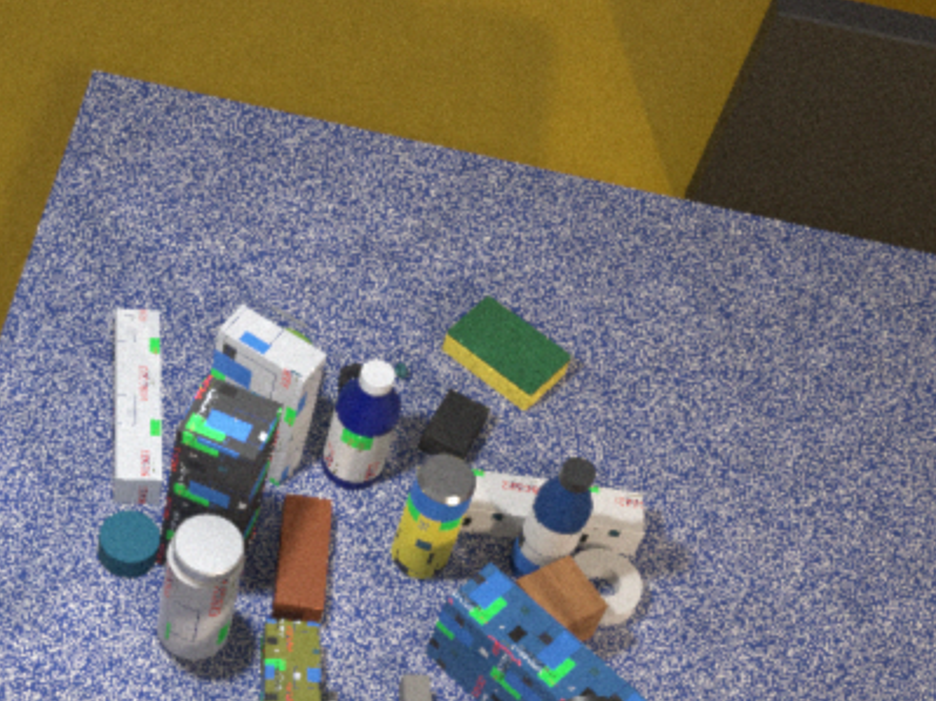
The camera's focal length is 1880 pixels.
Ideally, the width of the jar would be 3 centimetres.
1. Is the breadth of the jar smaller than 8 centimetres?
yes
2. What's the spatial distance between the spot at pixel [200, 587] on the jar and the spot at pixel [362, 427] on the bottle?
approximately 25 centimetres
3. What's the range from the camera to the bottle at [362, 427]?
approximately 171 centimetres
